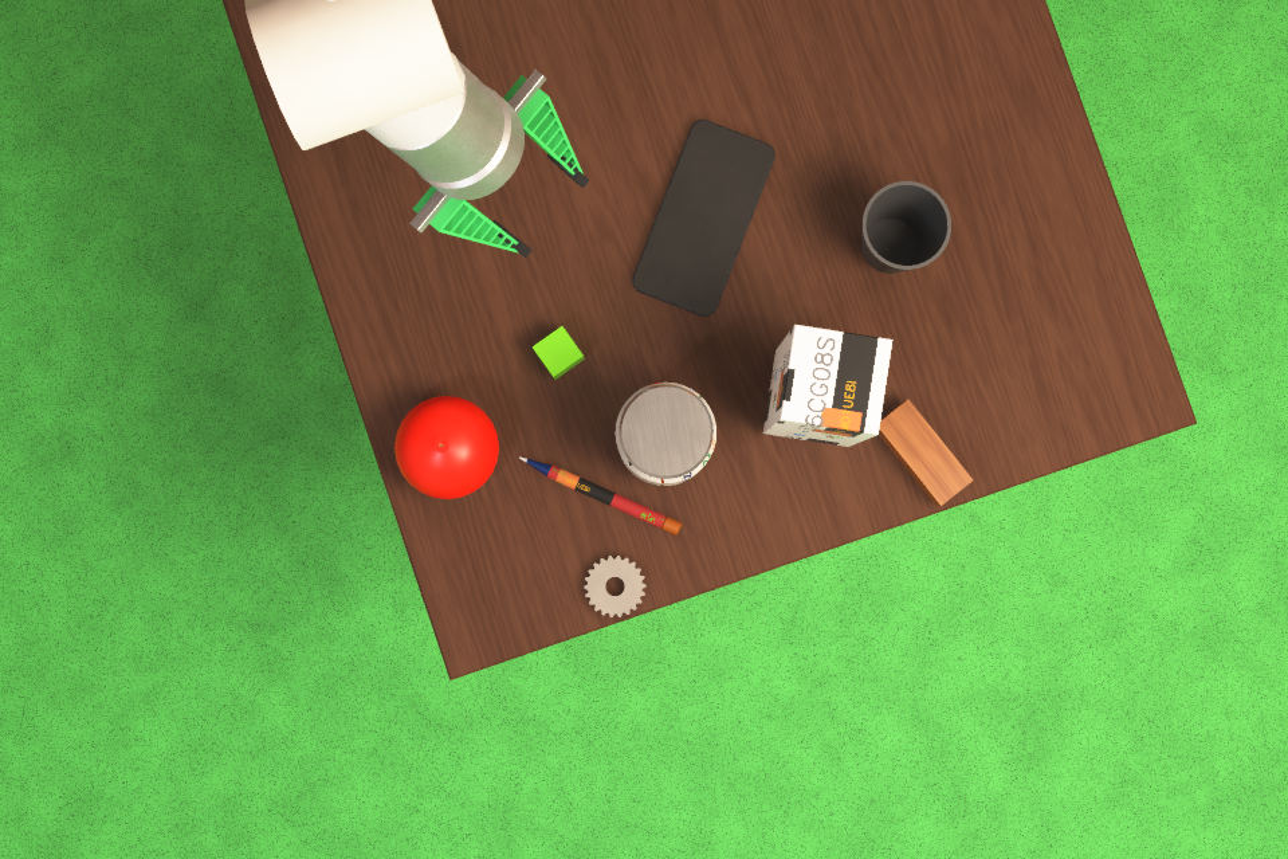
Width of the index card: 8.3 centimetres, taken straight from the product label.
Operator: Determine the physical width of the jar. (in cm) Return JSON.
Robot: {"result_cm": 8}
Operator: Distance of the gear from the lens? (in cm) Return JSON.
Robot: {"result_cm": 154}
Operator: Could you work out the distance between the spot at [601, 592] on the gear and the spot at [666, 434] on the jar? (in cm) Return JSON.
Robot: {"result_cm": 18}
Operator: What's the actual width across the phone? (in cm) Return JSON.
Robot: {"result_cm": 7}
